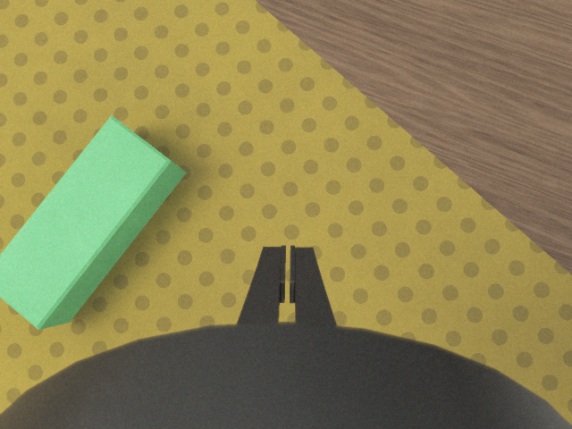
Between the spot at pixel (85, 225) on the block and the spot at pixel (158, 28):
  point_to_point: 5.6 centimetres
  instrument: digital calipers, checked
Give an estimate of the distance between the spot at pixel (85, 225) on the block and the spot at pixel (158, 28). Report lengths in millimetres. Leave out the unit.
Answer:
56
